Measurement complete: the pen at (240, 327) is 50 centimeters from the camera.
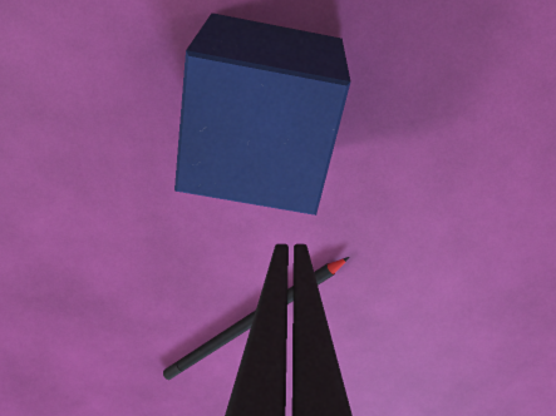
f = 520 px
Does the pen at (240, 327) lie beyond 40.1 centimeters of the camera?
yes
